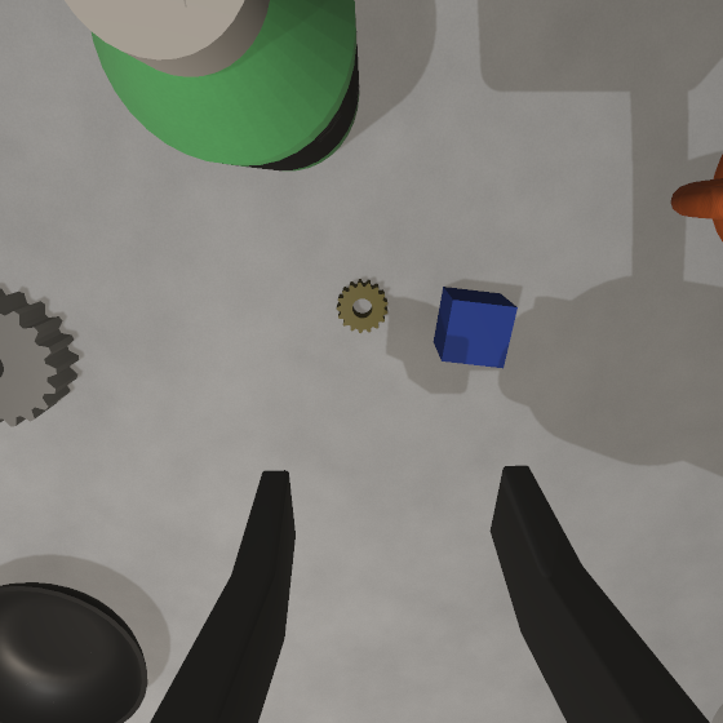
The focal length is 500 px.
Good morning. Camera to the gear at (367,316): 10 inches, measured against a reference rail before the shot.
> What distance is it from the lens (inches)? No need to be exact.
10
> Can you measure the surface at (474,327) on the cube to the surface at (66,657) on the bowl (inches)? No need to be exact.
14
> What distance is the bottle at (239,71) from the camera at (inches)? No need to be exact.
4
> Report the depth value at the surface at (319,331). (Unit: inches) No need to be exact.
11
